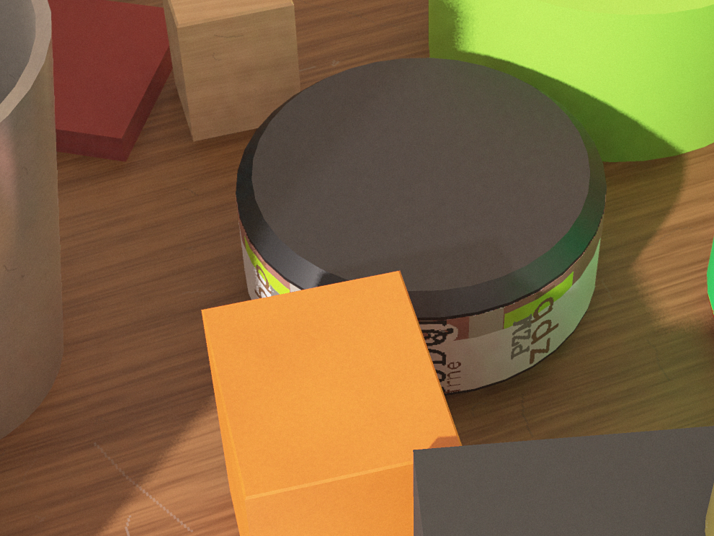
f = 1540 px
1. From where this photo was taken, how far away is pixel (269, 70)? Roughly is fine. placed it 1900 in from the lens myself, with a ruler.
I think there's been a mix-up: it looks like 16 in, not 1900 in.
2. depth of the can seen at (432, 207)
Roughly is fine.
Somewhere near 13 in.
